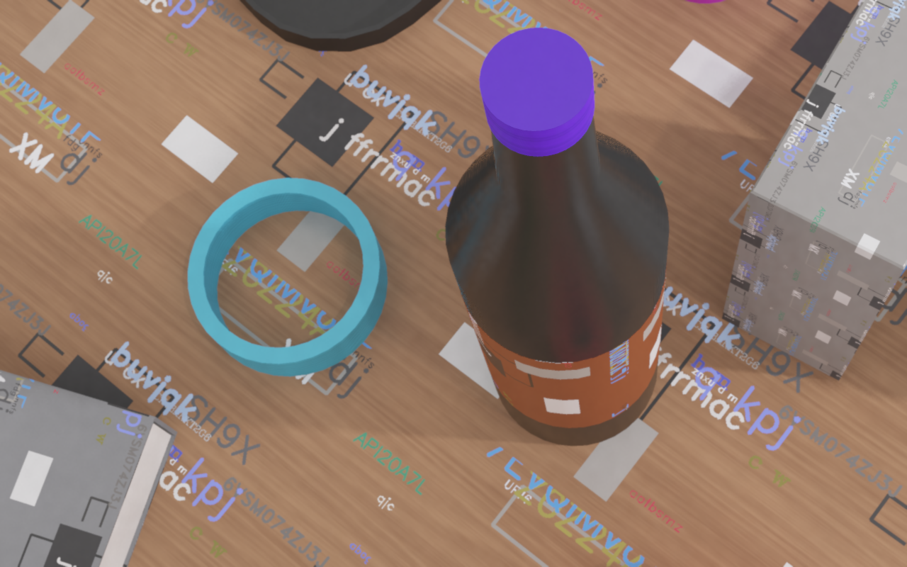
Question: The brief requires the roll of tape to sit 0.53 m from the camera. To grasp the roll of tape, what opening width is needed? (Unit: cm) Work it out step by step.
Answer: Distance from the camera ≈ 67.4 cm
Opposite edges: (219, 206), (359, 346)
Size in the image = sqrt((359 - 219)^2 + (346 - 206)^2) = 198 px
Focal length ≈ 1430 px
Actual size = distance from the camera * size in the image / focal length = 67.4 * 198 / 1430 = 9.3 cm
